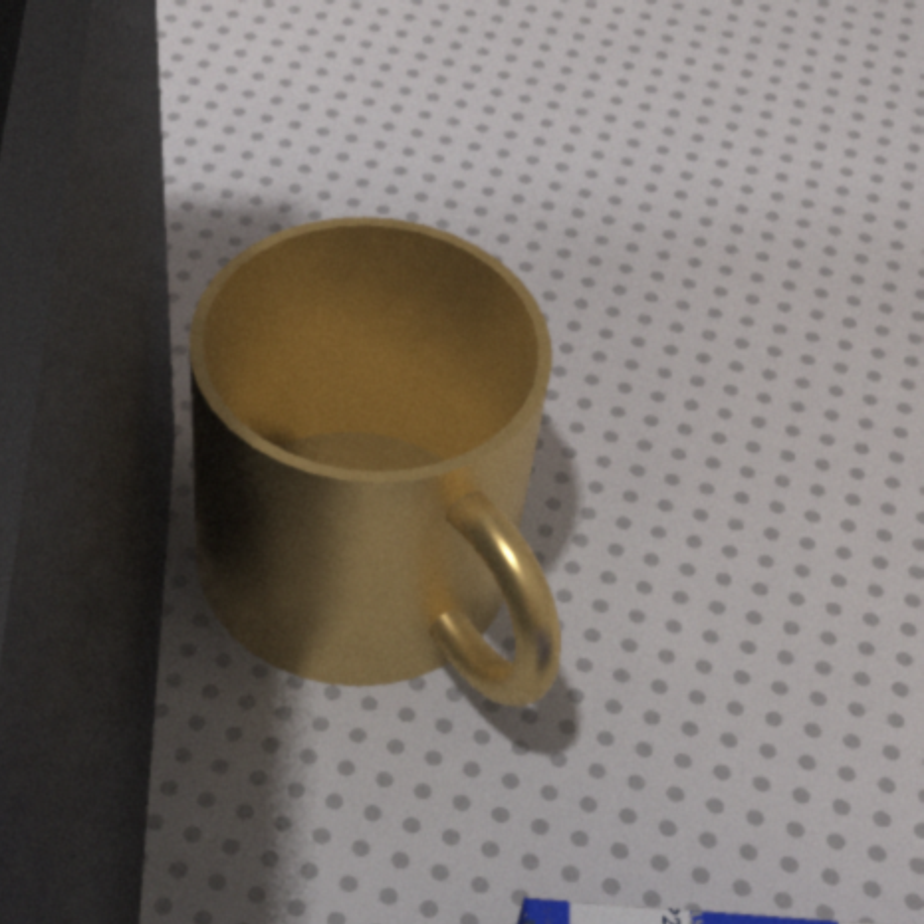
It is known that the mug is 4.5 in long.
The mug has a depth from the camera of 19 in.
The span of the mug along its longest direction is 4.5 in.
